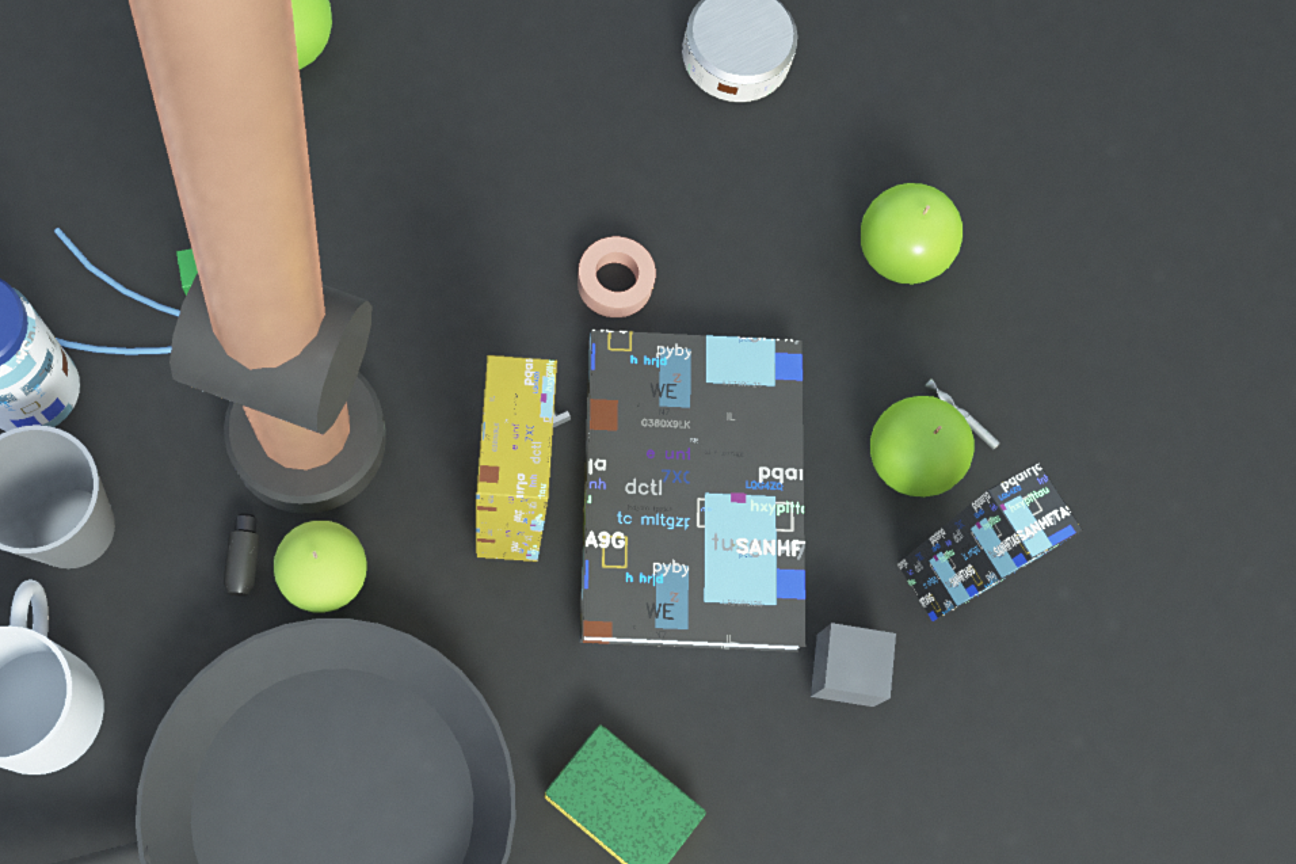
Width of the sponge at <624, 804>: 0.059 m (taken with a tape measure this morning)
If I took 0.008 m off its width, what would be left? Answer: 0.051 m
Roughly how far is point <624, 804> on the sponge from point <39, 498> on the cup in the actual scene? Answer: 0.453 m
